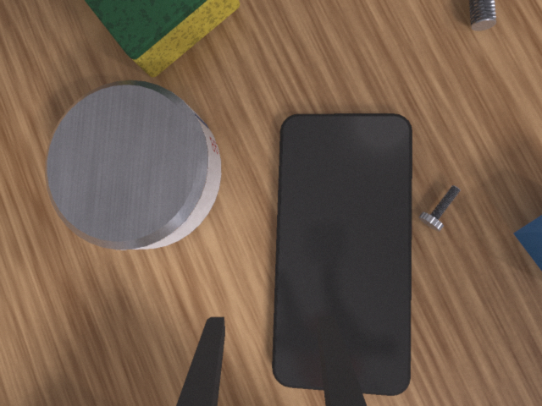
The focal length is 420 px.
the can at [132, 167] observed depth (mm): 204
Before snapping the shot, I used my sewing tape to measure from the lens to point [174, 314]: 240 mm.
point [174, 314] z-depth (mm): 240
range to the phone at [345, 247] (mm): 223
